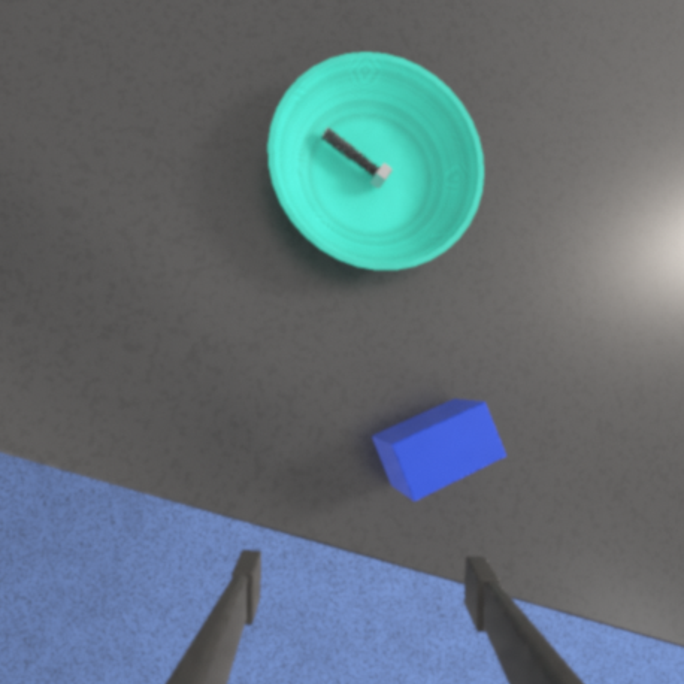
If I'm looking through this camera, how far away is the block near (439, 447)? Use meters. About 0.234 m.
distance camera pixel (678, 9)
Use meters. About 0.33 m.
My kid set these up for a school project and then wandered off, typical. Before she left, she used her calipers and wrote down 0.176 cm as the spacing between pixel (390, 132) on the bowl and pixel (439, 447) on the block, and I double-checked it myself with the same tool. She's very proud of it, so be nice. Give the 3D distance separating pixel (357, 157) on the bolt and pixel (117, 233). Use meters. About 0.131 m.
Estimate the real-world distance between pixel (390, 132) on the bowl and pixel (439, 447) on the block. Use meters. That 0.176 cm doesn't fit this picture. I'd estimate 0.176 m.
